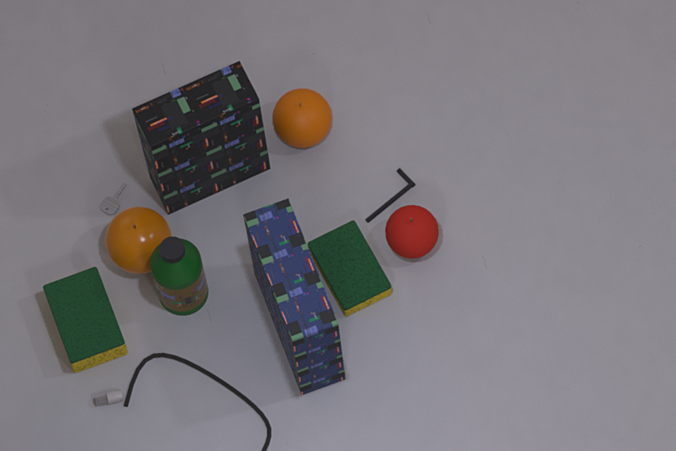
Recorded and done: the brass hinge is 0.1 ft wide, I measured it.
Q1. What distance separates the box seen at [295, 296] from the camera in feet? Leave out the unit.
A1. 10.9

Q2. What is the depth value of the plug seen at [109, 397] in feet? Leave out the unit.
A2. 11.4

